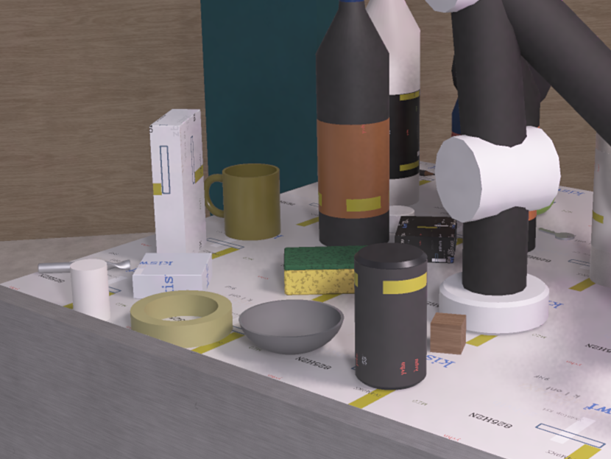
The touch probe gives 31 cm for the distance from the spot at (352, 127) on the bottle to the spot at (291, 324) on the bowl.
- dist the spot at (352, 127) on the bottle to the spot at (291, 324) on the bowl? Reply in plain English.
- 31 cm
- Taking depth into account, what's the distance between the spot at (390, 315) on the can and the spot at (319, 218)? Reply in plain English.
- 45.3 cm
